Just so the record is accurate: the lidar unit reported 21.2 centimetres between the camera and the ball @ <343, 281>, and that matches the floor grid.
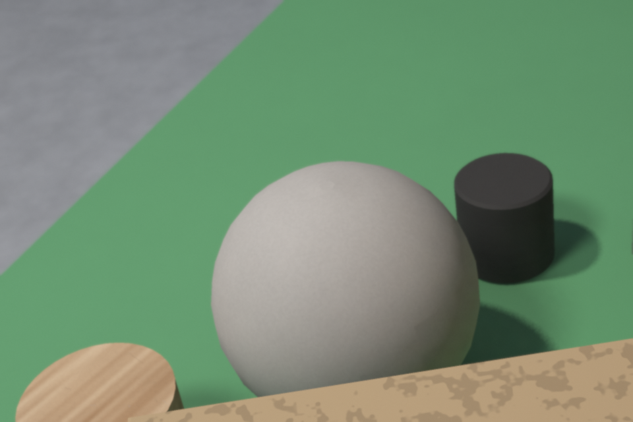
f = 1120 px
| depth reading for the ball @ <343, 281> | 21.2 centimetres |
